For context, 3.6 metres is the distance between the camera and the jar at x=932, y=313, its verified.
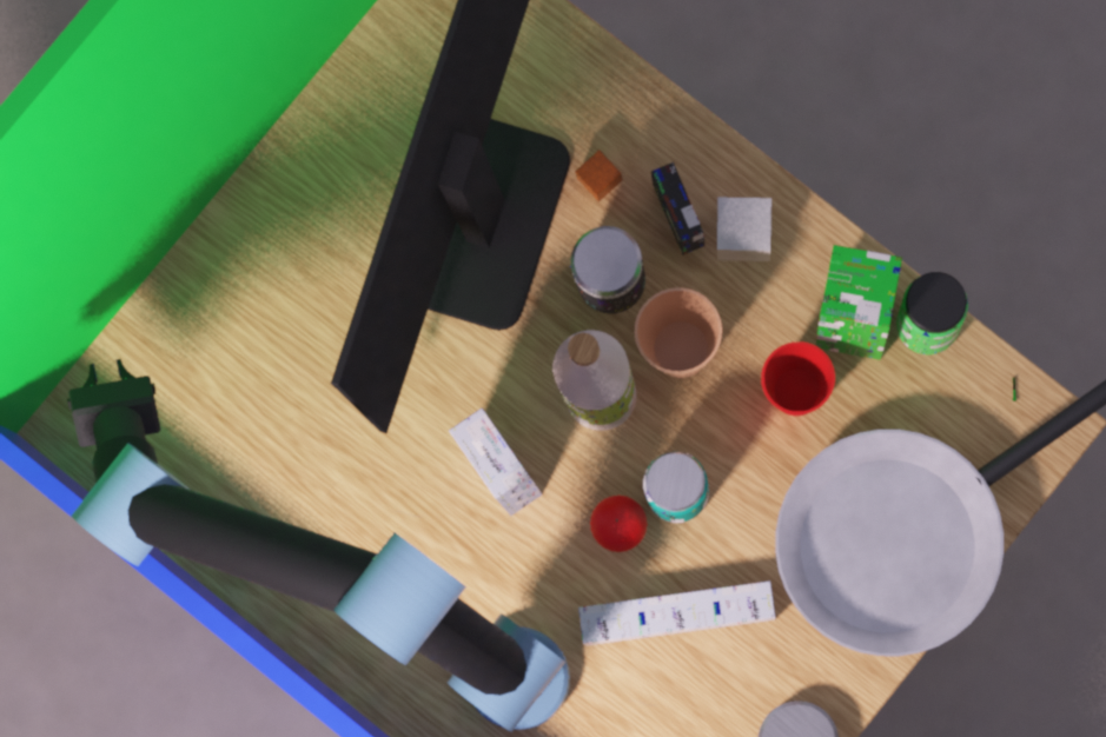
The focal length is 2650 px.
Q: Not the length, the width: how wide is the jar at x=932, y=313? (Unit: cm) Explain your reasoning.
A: Depth = 360.0 cm, as given
Opposite edges: (901, 303), (962, 323)
Size in pixels = √((962 − 901)² + (323 − 303)²) = 64 px
True size = depth × size in pixels / focal length = 360.0 × 64 / 2650 = 8.7 cm
